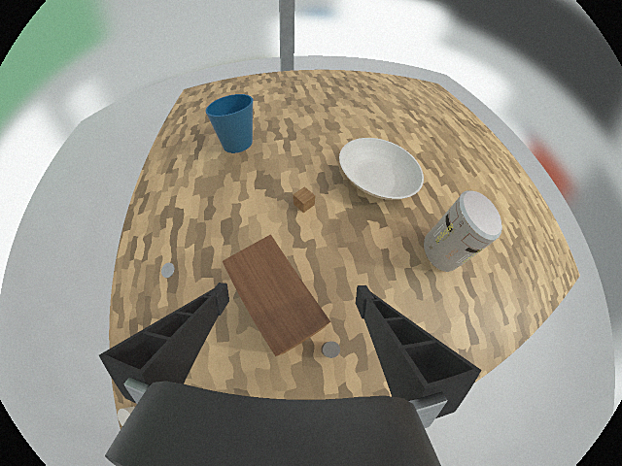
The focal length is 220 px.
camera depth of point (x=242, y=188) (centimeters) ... 35
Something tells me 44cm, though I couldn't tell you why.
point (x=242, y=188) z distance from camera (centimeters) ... 35
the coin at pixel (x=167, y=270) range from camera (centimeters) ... 27
